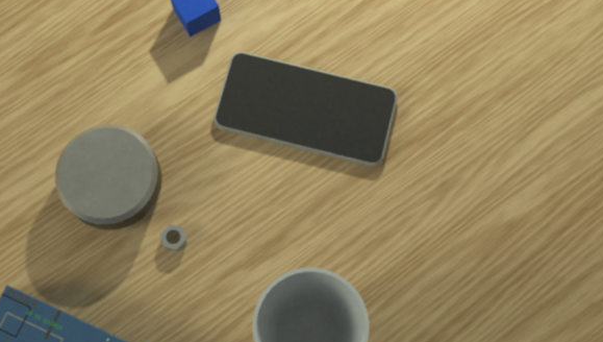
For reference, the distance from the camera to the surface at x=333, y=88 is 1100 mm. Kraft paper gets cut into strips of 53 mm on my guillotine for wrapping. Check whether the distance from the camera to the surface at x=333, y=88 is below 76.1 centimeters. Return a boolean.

False

